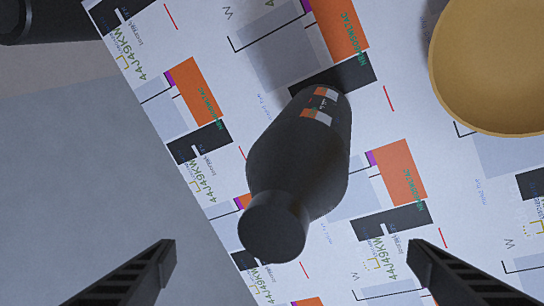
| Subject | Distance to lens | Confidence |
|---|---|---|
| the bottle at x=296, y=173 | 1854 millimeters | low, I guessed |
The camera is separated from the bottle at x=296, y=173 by 158 millimeters.
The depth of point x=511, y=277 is 330 millimeters.
